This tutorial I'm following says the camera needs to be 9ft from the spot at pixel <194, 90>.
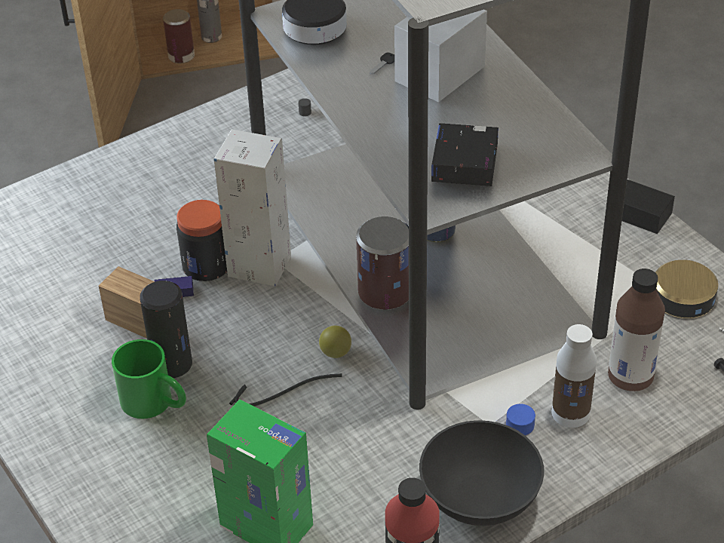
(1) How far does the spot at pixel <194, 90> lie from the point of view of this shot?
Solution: 12ft.
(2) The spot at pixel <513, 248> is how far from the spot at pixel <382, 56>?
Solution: 1.1ft.
